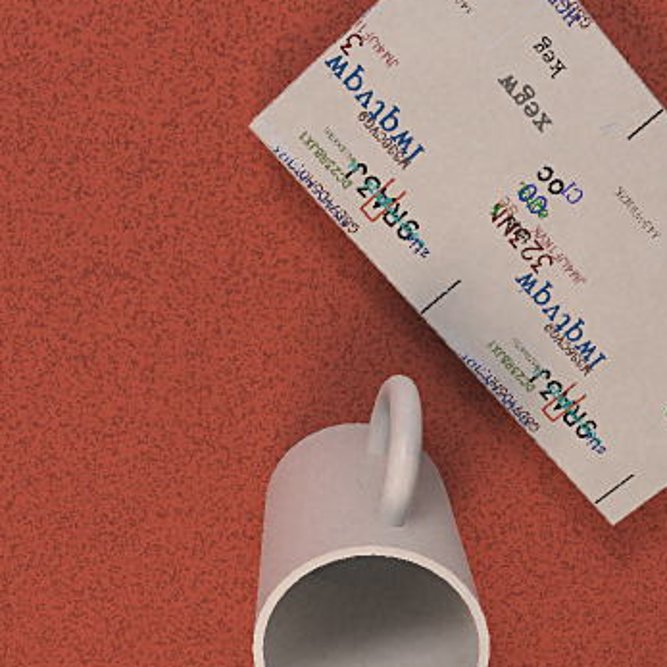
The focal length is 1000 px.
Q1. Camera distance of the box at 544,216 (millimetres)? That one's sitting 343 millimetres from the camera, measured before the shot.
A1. You said it's 343 millimetres.

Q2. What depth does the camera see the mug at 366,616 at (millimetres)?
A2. It's 384 millimetres away.

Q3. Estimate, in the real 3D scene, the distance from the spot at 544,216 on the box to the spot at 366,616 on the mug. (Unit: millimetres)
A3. I get 165 millimetres.

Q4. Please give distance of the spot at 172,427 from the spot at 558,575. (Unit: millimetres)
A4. 167 millimetres

